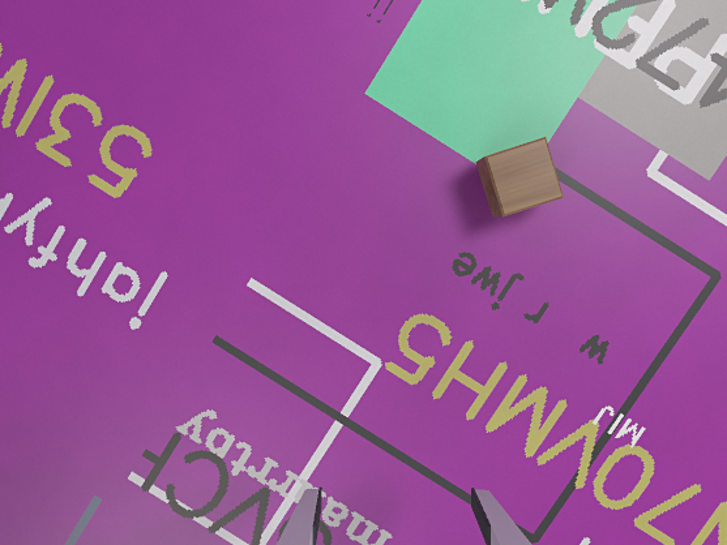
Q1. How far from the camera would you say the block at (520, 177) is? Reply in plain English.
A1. The z-distance from the camera to the block at (520, 177) is 7.1 in.

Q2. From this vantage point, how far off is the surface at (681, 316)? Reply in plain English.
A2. The z-distance from the camera to the surface at (681, 316) is 8 in.

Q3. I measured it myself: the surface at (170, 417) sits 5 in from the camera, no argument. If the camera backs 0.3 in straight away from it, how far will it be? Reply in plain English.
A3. That would be 5.3 in.

